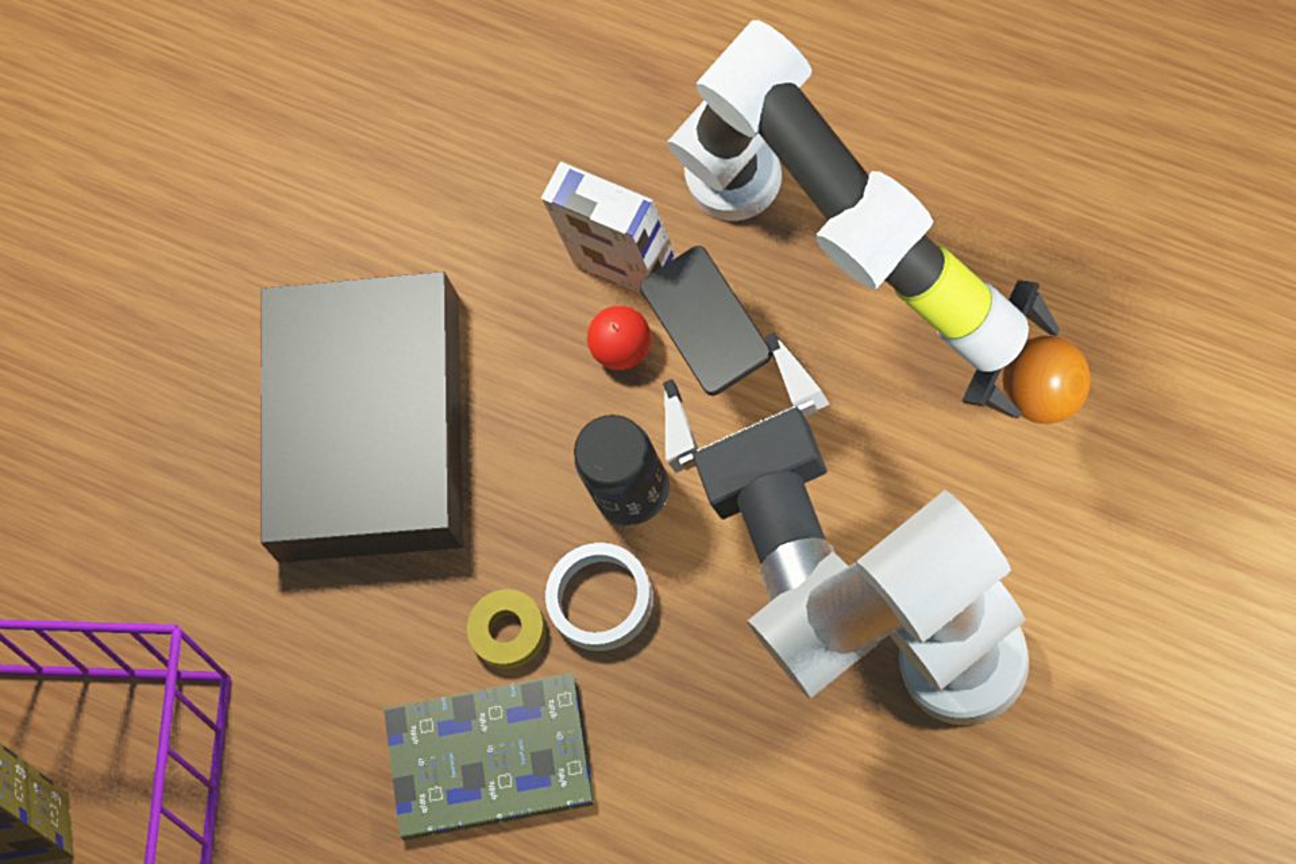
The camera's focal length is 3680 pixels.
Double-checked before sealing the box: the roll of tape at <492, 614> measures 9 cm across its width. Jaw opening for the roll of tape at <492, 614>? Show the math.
True span ≈ 9.0 cm (from the question)
There's nothing to calculate: the width is 9.0 cm.
